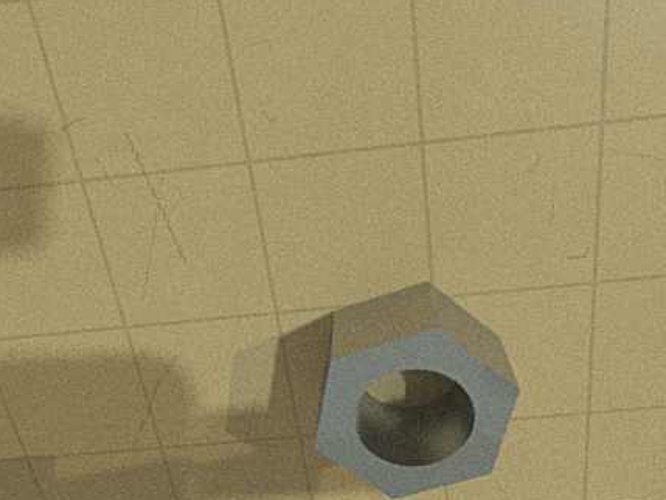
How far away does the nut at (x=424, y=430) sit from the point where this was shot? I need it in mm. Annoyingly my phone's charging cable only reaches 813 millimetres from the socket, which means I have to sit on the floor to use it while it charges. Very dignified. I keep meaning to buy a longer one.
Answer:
146 millimetres.
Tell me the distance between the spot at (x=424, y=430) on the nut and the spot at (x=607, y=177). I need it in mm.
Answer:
68 millimetres.
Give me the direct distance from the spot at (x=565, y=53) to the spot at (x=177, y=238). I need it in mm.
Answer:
87 millimetres.
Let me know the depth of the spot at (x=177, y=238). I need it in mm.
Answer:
139 millimetres.
